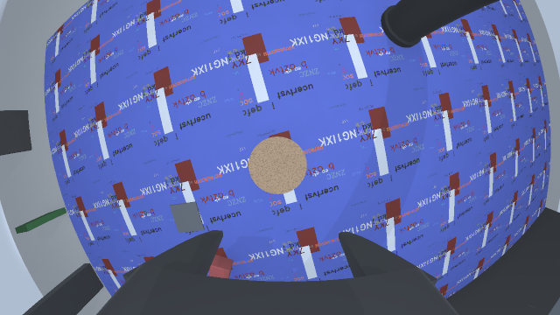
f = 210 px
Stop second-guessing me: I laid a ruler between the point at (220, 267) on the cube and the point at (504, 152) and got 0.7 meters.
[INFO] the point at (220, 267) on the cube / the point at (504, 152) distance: 0.7 meters
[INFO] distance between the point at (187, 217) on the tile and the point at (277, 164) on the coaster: 0.18 meters
